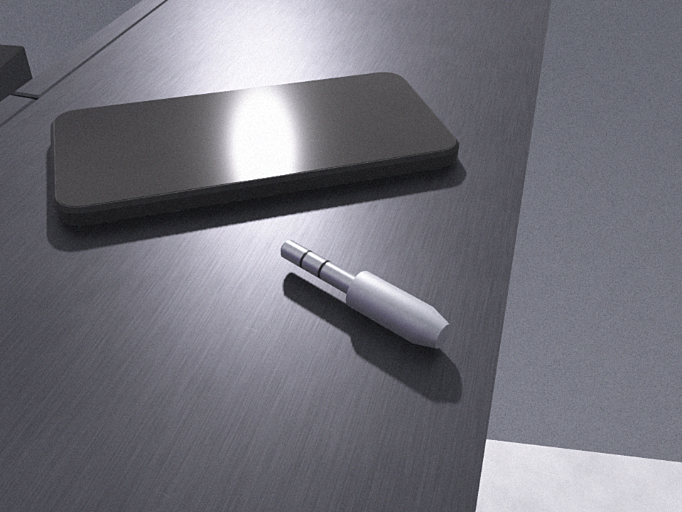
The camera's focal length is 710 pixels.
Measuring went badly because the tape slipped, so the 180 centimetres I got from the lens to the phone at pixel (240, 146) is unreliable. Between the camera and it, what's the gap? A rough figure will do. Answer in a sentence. The phone at pixel (240, 146) is at a depth of 27 centimetres.
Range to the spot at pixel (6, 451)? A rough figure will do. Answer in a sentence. The depth at the spot at pixel (6, 451) is 18 centimetres.
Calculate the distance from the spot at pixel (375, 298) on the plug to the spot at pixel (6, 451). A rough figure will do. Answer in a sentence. Measured in 3D, the distance from the spot at pixel (375, 298) on the plug to the spot at pixel (6, 451) is 10 centimetres.
